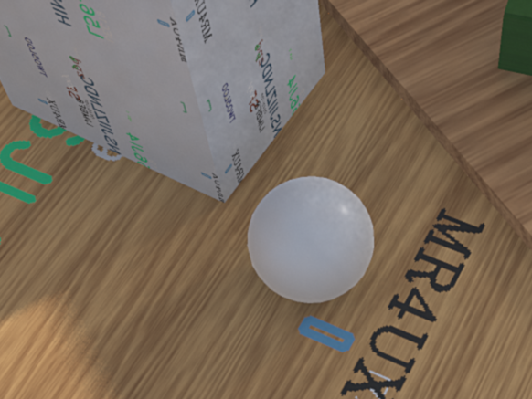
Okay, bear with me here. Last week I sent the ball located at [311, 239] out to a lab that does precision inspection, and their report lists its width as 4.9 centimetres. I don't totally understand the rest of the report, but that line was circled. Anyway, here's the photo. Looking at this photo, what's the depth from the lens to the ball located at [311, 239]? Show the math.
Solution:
Physical size ~ 4.9 cm (given)
Edge pixels: (248, 239), (373, 239)
Size in pixels = 373 - 248 = 125 px
Focal length ~ 1000 px
Depth = focal length * physical size / size in pixels = 1000 * 4.9 / 125 = 39.2 cm
